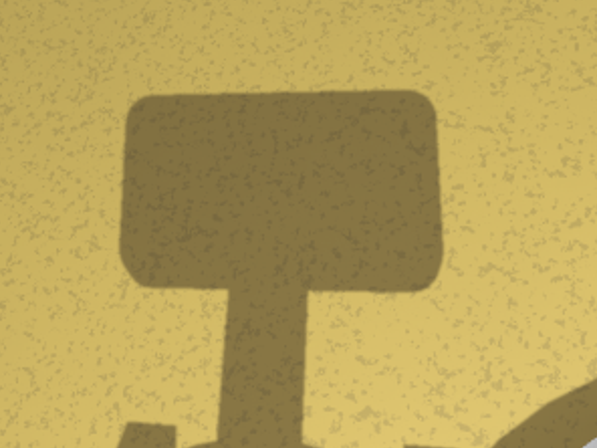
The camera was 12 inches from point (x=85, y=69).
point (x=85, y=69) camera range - 12 inches
